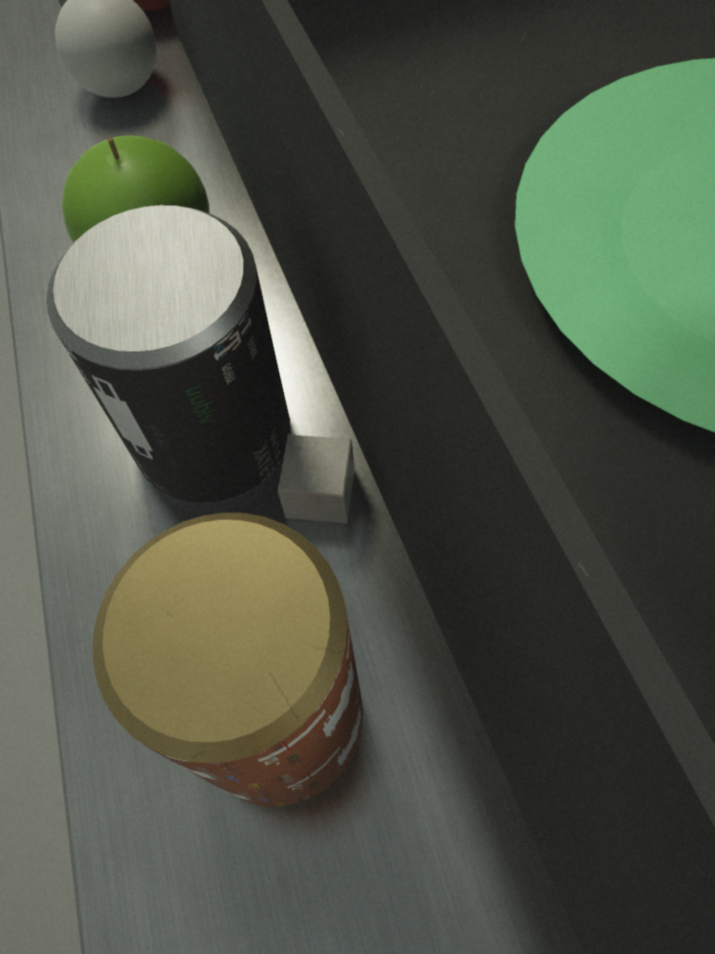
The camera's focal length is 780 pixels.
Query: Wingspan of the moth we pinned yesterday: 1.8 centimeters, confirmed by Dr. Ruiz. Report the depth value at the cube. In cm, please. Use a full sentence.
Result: Along the camera's viewing axis, the cube is 32.3 centimeters out.
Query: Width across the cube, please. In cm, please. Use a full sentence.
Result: Measured across, the cube comes to 3.1 centimeters.
